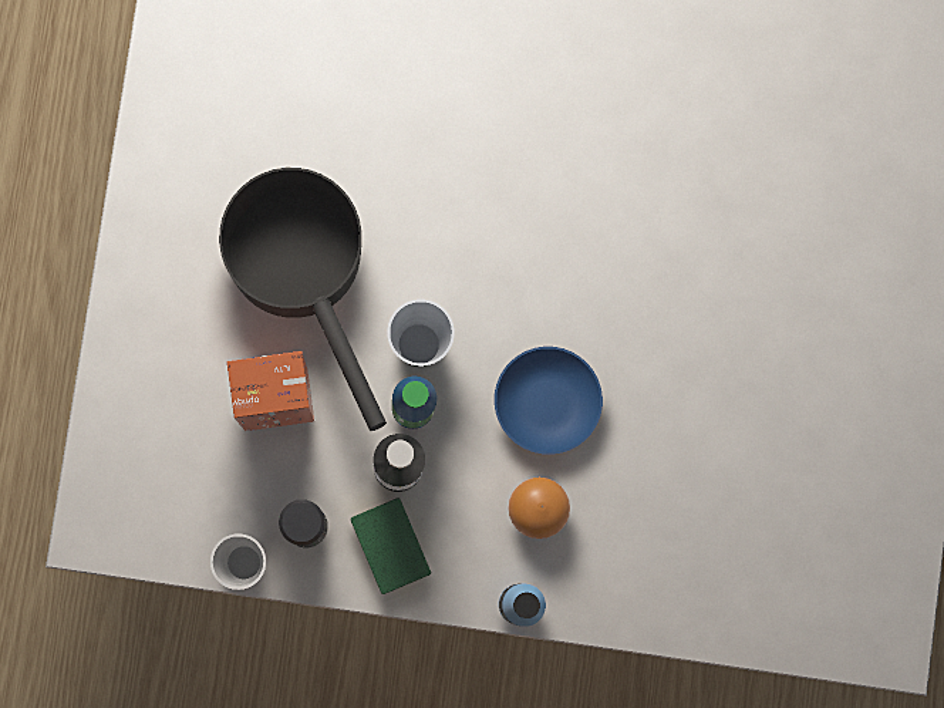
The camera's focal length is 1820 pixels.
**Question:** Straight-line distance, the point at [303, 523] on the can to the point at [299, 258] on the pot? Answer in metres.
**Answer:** 0.36

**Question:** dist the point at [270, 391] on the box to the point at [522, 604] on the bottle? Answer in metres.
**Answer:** 0.38

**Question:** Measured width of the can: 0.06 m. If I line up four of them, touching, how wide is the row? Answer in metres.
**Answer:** 0.24

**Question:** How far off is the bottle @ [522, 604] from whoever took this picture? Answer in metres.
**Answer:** 2.25

